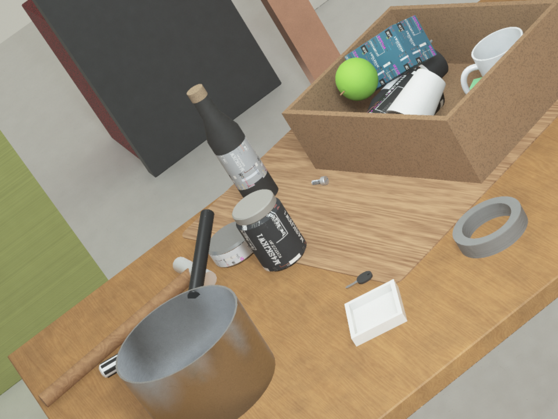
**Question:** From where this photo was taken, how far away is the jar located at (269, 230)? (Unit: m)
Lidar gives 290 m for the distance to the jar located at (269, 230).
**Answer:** It looks closer to 2.39 m, so I'd double-check that 290 m.

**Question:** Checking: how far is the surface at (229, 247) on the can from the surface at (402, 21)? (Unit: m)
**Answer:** 0.46 m.

